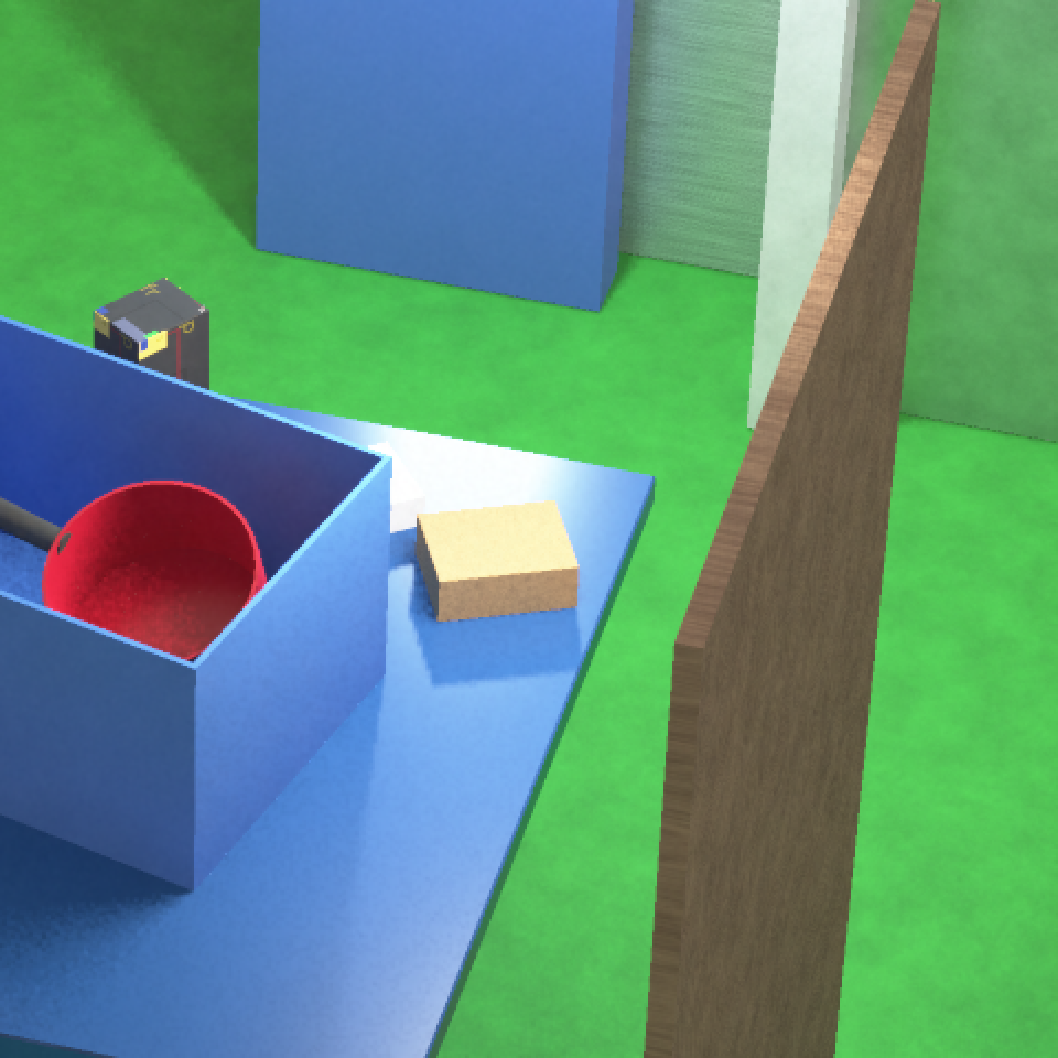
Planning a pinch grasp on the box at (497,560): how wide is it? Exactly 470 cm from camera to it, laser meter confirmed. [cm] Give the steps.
Distance = 470.0 cm (your figure)
Edge pixels: (423, 568), (572, 552)
Span in pixels = √((572 - 423)² + (568 - 552)²) = 150 px
Focal length ≈ 5830 px
Physical span = distance · span in pixels / focal length = 470.0 · 150 / 5830 = 12.1 cm
